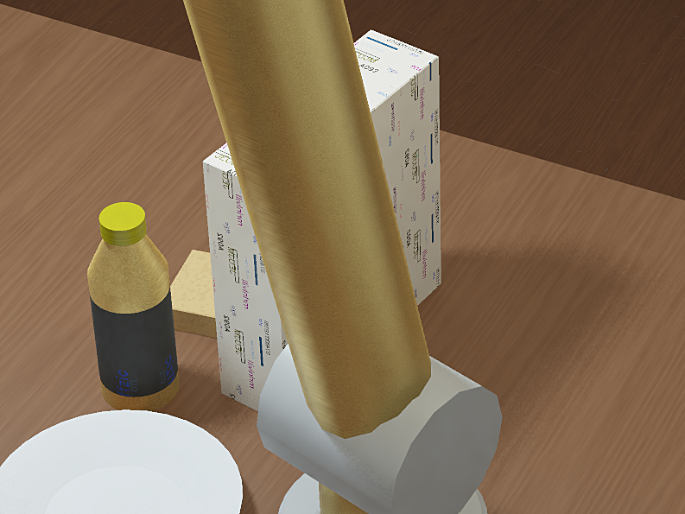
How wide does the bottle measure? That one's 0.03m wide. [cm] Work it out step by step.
Real size = 3.0 cm (given)
There's nothing to calculate: the width is 3.0 cm.
